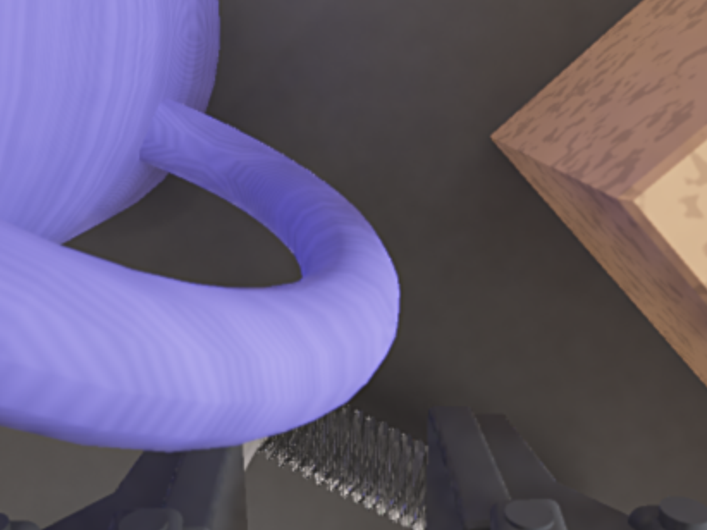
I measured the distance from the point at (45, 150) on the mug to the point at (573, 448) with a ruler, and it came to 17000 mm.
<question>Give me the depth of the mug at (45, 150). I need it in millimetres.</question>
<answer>roughly 65 mm</answer>
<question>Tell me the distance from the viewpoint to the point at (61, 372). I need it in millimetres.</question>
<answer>roughly 34 mm</answer>
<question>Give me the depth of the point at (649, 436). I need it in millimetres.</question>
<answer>roughly 142 mm</answer>
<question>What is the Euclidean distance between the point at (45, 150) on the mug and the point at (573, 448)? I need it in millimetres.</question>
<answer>I think there's been a mix-up: it looks like 117 mm, not 17000 mm.</answer>
